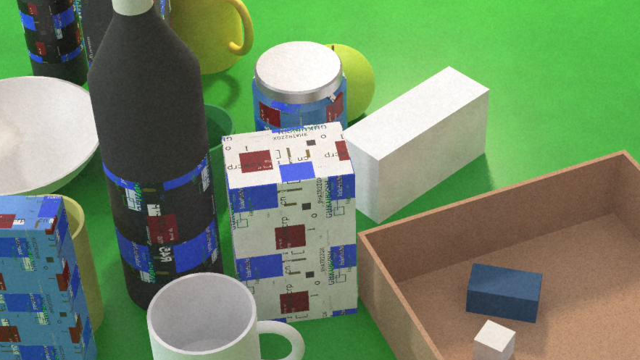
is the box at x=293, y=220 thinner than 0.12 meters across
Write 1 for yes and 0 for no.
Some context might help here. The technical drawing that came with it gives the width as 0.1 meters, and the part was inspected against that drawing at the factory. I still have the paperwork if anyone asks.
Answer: 1
